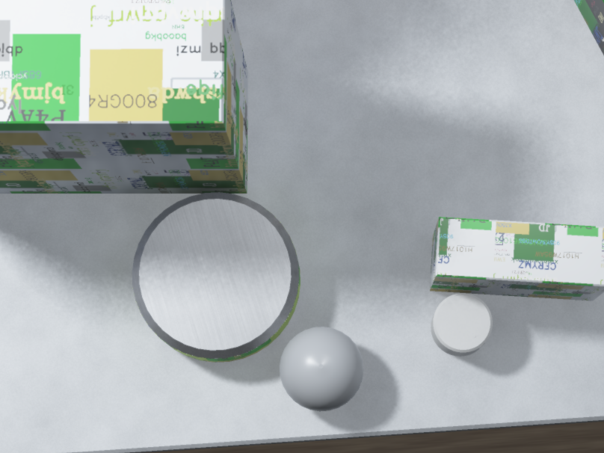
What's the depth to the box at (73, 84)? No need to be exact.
33 inches

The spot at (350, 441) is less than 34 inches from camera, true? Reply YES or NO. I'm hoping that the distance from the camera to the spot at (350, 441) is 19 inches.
NO

